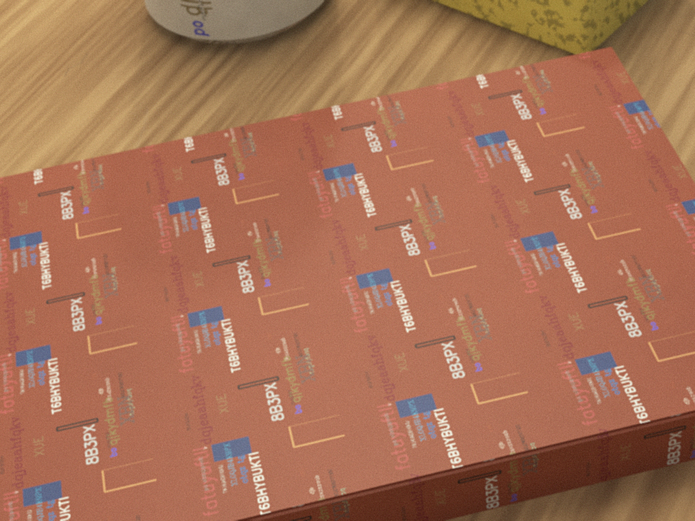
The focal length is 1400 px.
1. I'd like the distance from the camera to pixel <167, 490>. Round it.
37 cm.
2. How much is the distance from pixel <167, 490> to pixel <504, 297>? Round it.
11 cm.
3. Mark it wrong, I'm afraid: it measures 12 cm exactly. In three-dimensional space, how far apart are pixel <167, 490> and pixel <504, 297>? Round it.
12 cm.
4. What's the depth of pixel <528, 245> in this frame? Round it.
45 cm.
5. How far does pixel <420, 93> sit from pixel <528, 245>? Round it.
9 cm.
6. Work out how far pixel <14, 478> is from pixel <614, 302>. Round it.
19 cm.
